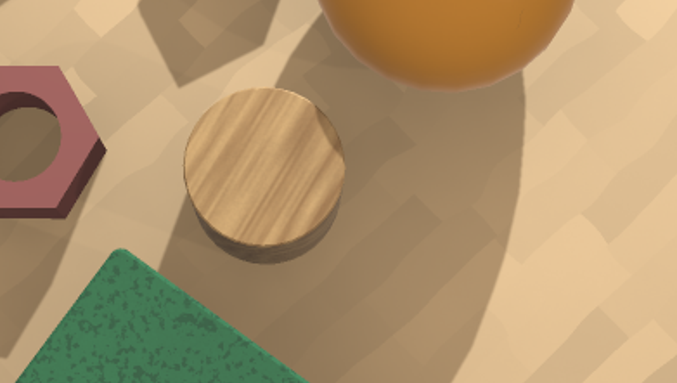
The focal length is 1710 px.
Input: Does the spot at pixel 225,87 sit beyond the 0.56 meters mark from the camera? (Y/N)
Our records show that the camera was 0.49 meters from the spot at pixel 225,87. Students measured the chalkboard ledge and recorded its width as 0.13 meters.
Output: N
